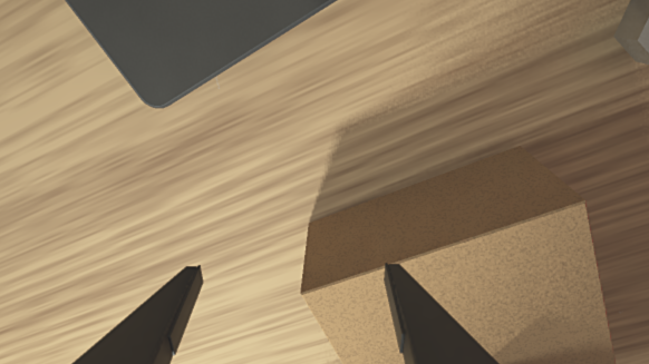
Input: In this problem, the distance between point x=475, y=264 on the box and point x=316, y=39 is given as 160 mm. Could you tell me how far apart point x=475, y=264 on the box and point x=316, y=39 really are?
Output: 160 mm.
